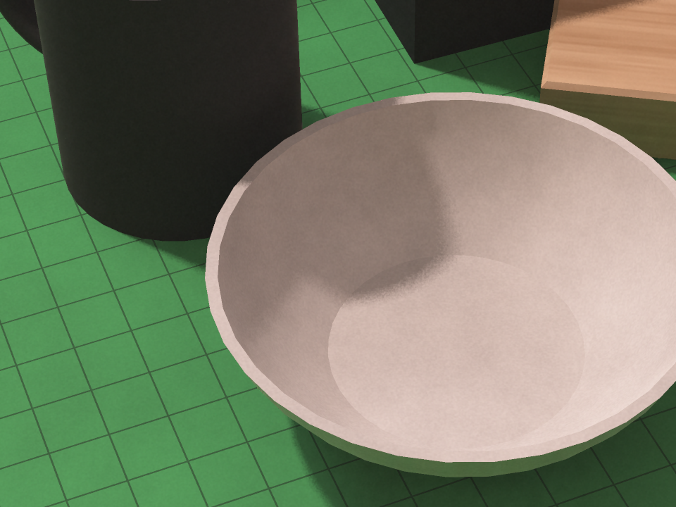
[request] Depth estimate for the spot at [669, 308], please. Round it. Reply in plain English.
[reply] The spot at [669, 308] sits about 0.46 metres away.
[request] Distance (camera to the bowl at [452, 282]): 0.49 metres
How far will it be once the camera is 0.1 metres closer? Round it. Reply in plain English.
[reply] That comes to 0.39 metres.
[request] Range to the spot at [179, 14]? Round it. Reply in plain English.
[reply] The camera is 0.45 metres from the spot at [179, 14].
